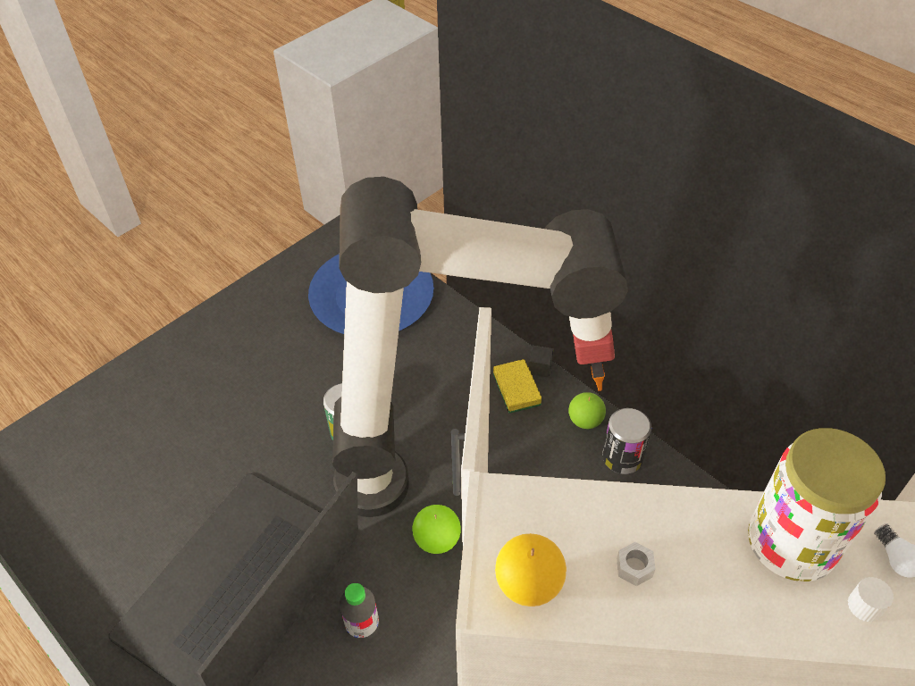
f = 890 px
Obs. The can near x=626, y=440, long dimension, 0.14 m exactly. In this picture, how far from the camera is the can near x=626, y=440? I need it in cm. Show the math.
Real size ≈ 14.0 cm (from the question)
Edges: (618, 473), (634, 409)
Apparent size = √((634 − 618)² + (473 − 409)²) = 66 px
Distance = focal length × real size / apparent size = 890 × 14.0 / 66 = 188.8 cm
